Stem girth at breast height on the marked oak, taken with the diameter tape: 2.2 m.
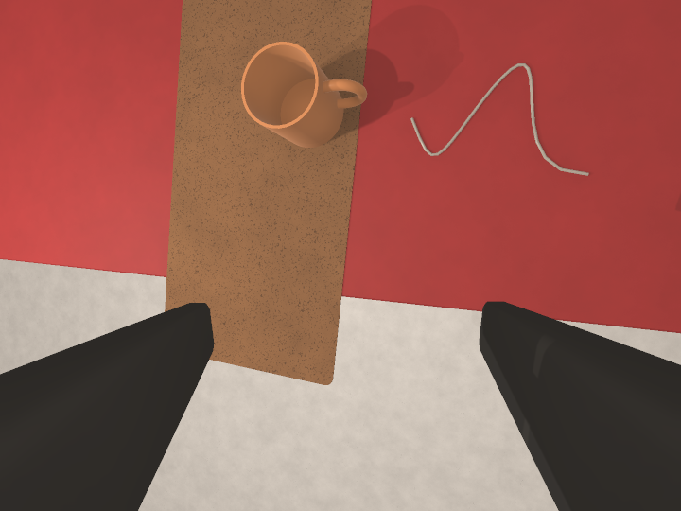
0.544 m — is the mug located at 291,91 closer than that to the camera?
yes

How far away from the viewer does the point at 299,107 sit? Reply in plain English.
Somewhere near 0.445 m.

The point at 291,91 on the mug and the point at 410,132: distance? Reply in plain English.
Just about 0.15 m.

